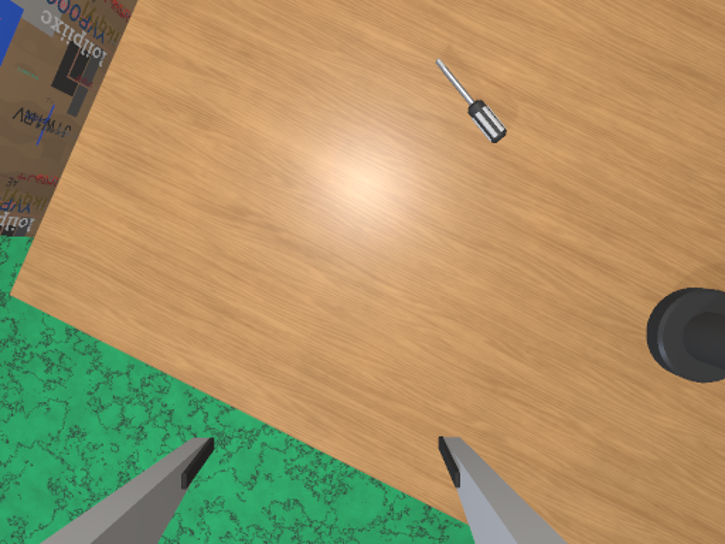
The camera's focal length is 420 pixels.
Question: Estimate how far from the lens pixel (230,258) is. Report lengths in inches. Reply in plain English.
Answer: The distance from the camera to pixel (230,258) is 16.7 inches.

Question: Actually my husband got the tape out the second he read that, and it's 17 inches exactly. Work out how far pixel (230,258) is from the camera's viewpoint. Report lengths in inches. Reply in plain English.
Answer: The distance between the lens and pixel (230,258) is 17 inches.

